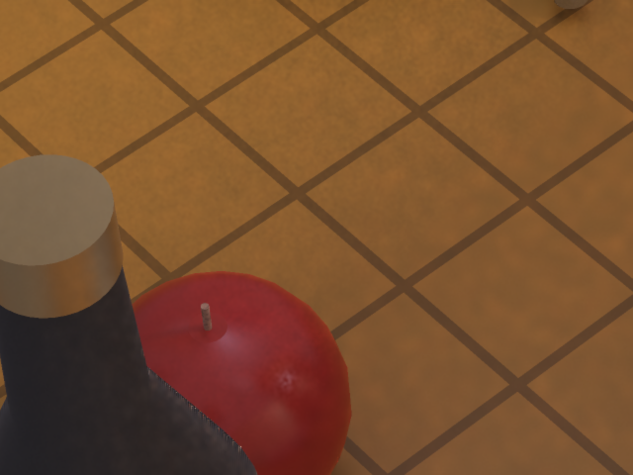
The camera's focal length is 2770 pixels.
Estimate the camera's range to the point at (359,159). 38.3 in.
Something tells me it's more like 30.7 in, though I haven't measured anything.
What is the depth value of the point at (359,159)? 38.3 in.
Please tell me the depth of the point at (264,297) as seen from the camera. 33.3 in.
